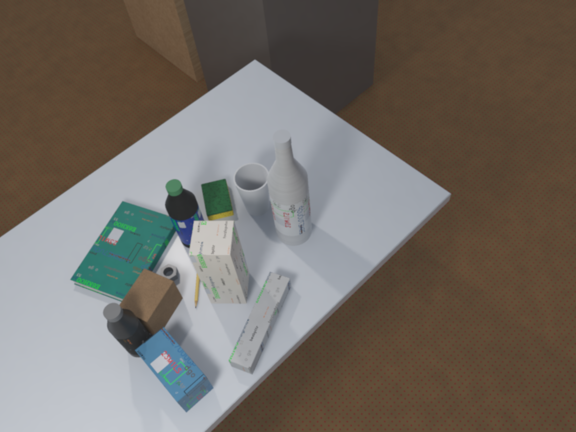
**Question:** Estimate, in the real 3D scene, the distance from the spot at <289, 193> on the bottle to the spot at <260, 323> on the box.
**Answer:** 248 millimeters

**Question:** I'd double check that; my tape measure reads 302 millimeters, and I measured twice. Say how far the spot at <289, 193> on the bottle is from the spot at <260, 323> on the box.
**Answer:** 302 millimeters

